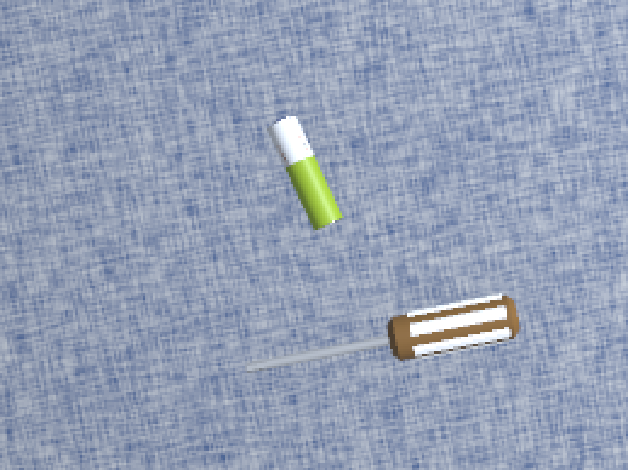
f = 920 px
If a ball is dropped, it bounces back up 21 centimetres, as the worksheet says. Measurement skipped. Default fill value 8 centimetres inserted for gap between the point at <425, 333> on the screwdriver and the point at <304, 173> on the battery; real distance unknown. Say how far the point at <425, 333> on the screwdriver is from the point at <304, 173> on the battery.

That's roughly 8.8 centimetres.

